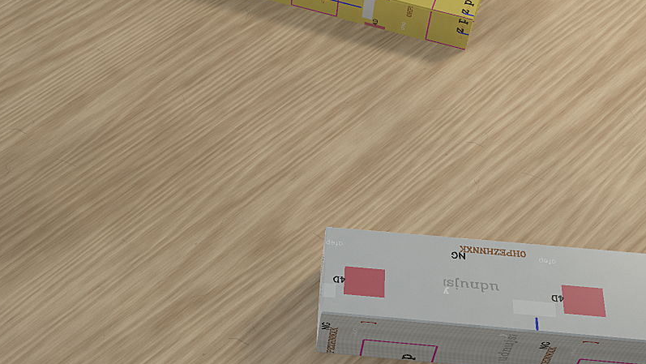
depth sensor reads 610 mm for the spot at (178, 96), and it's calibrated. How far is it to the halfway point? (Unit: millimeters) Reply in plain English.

Going by the figure you gave, it's 305 mm.

